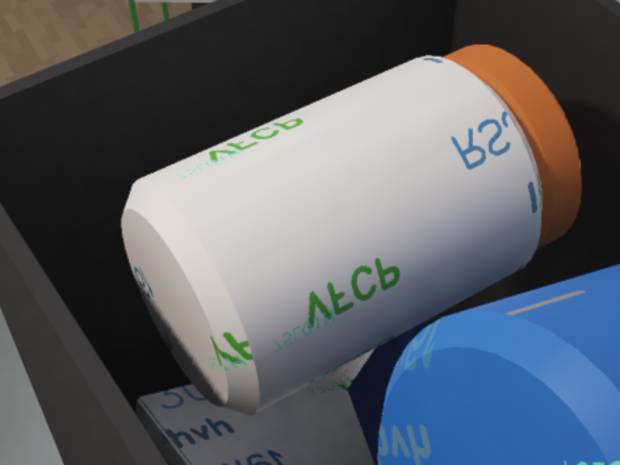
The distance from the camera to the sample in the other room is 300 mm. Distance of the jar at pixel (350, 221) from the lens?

around 266 mm

